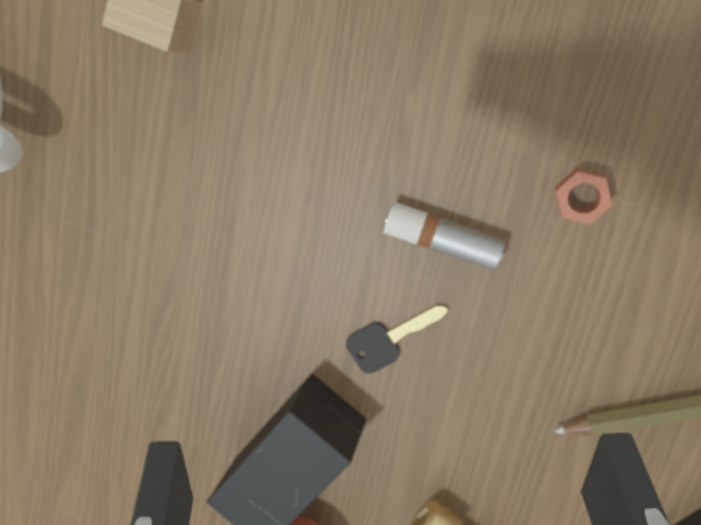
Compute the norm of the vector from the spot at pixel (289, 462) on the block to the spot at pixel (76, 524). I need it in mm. Around 170 mm.
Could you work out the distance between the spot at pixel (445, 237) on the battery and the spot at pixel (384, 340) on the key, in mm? Around 61 mm.
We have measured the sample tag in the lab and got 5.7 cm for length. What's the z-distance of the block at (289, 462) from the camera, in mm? Around 312 mm.
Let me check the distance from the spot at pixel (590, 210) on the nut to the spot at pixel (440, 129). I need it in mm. Around 70 mm.
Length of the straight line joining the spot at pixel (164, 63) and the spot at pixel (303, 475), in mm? Around 195 mm.
